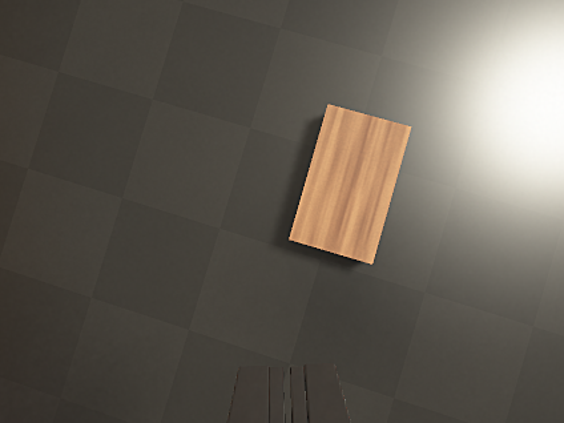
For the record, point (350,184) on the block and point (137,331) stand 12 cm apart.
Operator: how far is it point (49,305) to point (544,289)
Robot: 22.3 cm
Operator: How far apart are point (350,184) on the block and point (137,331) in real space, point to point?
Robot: 12 cm
